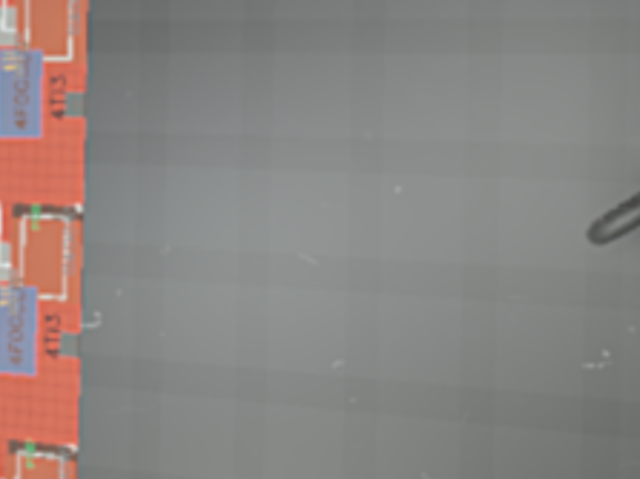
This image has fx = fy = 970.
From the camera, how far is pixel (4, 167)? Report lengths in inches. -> 64 inches
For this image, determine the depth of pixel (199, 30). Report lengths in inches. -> 20 inches
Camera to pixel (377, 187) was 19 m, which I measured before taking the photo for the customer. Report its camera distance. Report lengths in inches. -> About 19 inches, going by the photo. Is 19 m a typo?
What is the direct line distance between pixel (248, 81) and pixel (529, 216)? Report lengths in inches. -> 6 inches
